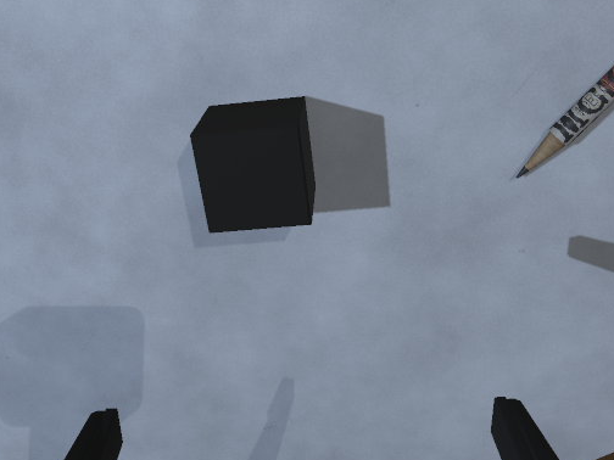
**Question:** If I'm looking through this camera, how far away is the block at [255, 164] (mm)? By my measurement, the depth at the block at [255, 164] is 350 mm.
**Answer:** 350

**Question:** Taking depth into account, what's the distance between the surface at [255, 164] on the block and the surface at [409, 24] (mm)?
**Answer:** 117

